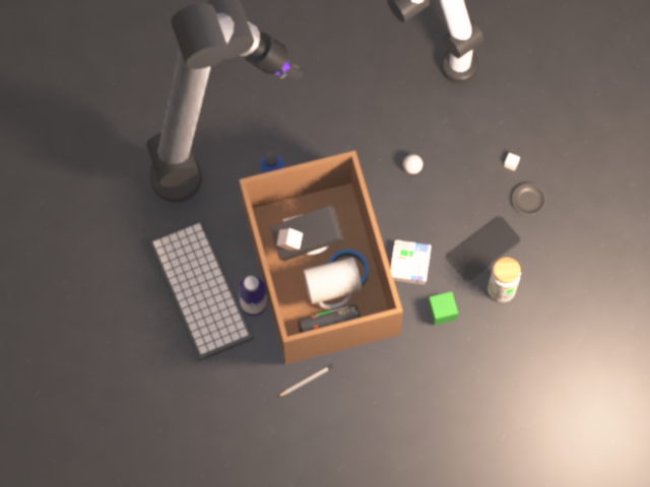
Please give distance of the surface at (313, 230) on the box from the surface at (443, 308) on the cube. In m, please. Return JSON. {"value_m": 0.33}
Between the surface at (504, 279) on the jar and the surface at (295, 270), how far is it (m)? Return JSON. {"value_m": 0.48}
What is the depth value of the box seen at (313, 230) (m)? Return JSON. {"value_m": 4.35}
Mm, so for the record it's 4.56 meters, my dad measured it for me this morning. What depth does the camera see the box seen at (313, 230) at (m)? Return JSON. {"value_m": 4.56}
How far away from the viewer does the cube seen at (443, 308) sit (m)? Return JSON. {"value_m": 4.58}
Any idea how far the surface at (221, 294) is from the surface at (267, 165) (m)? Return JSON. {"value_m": 0.32}
